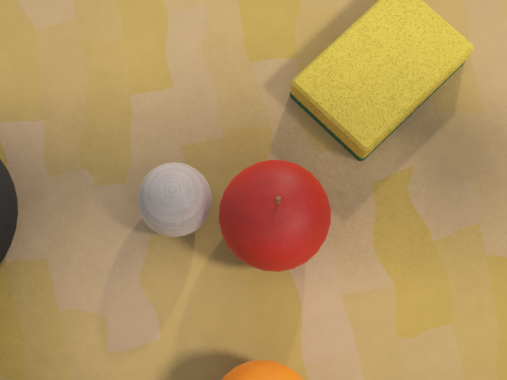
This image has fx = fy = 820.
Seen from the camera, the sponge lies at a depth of 54.5 cm.
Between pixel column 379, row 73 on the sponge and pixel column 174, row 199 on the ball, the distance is 16.4 cm.
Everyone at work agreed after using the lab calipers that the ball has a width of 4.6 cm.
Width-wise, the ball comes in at 4.6 cm.
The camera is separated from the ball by 49.9 cm.
